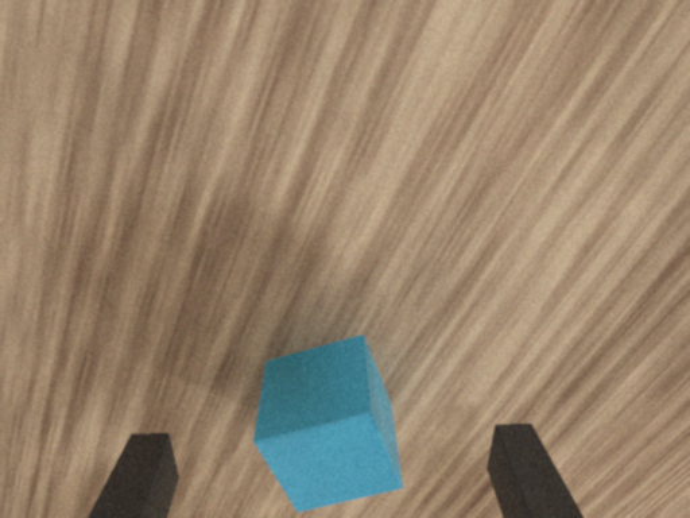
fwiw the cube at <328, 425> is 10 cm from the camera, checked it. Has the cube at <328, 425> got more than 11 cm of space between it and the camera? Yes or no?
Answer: No.
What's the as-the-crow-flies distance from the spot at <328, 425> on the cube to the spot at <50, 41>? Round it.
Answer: 8 cm.
